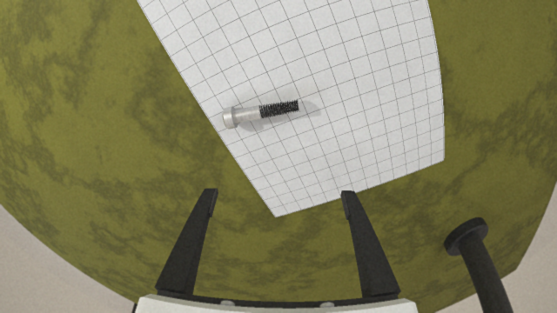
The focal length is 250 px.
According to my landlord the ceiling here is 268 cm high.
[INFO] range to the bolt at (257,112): 20 cm
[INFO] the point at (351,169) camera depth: 25 cm
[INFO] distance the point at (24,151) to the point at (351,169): 46 cm
